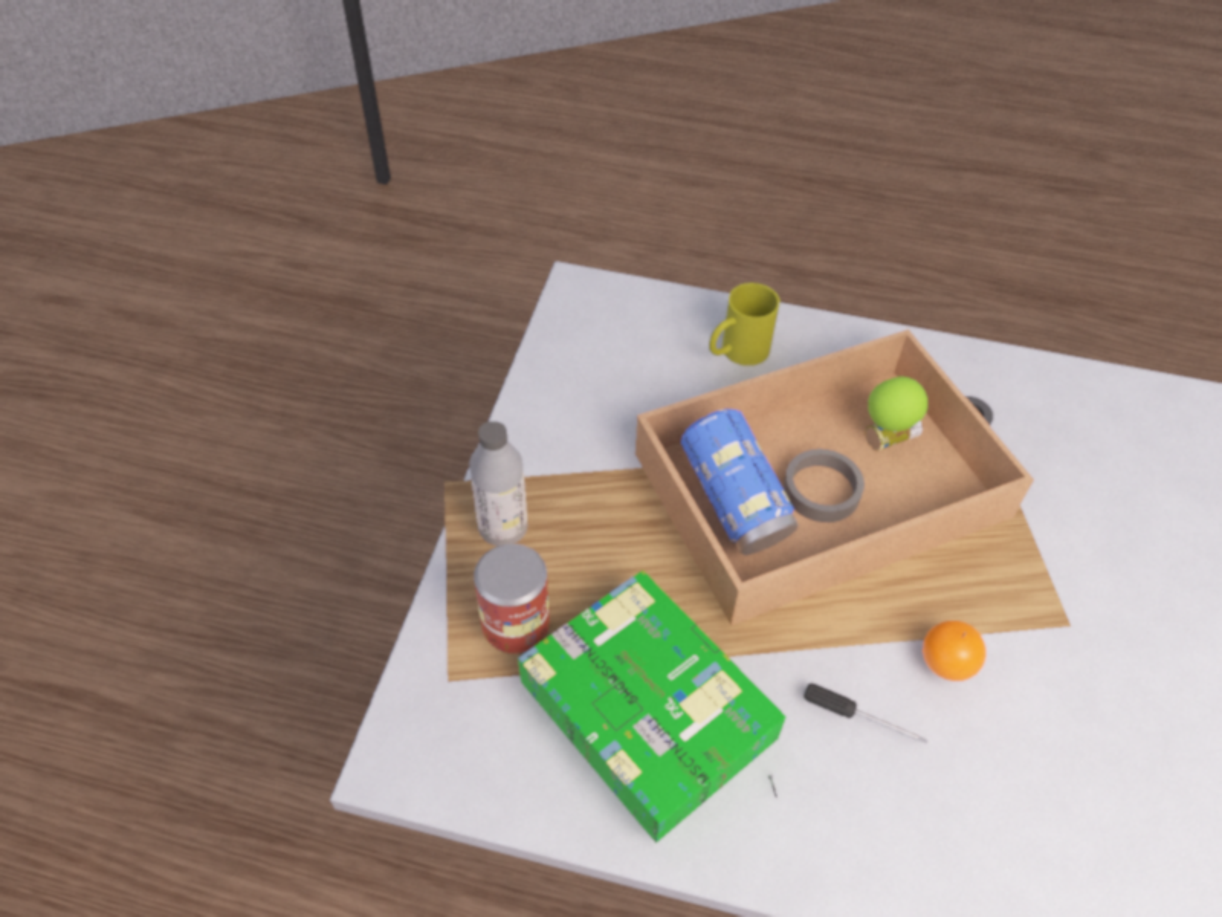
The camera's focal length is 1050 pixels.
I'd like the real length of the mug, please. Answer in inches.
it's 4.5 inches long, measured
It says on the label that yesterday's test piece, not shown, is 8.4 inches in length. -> 4.5
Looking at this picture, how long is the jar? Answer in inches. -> 6.9
